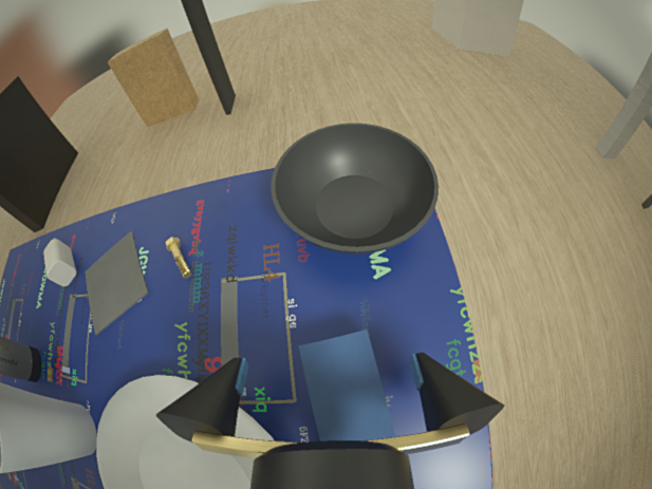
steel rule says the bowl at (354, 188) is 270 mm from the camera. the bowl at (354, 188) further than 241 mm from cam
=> yep
